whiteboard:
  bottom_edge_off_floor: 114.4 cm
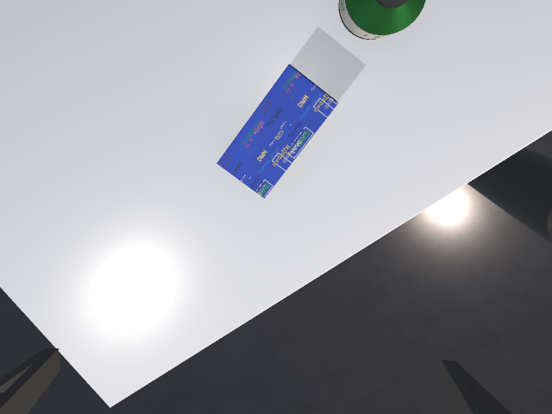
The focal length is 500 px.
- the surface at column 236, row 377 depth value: 156.1 cm
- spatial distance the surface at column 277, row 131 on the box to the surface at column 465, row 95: 19.8 cm
